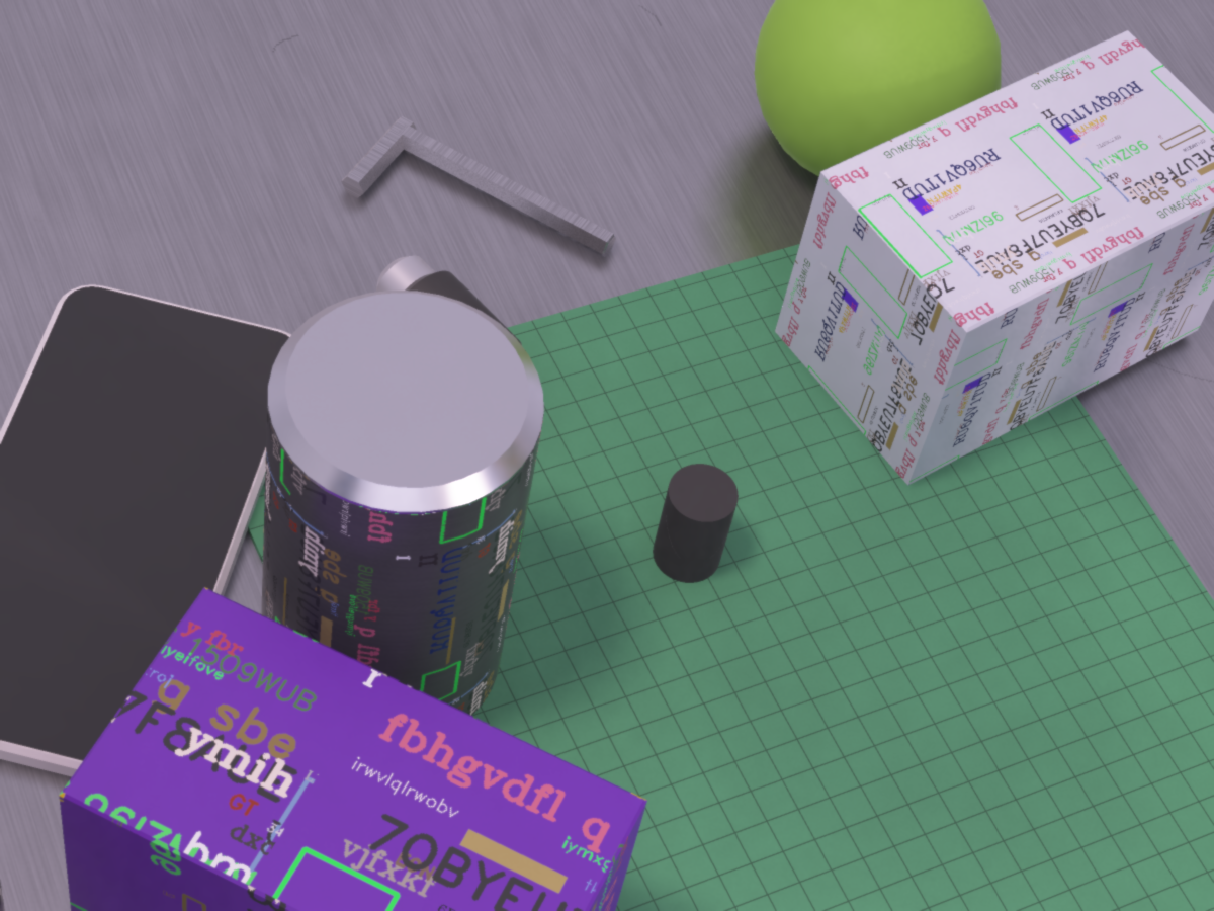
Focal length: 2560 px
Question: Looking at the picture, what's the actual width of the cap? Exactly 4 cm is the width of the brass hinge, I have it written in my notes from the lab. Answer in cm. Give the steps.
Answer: Depth: about 71.4 cm
Opposite edges: (662, 514), (727, 531)
Apparent size = sqrt((727 - 662)^2 + (531 - 514)^2) = 67 px
Physical size = depth * apparent size / focal length = 71.4 * 67 / 2560 = 1.9 cm
